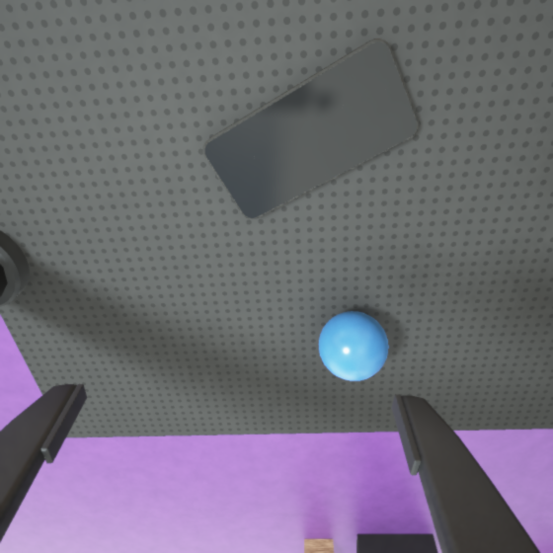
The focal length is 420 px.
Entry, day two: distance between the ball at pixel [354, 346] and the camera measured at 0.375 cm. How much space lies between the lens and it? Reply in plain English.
Roughly 0.375 m. The 0.375 cm figure must have the wrong number or unit.
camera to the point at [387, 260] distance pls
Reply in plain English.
Approximately 0.395 m.
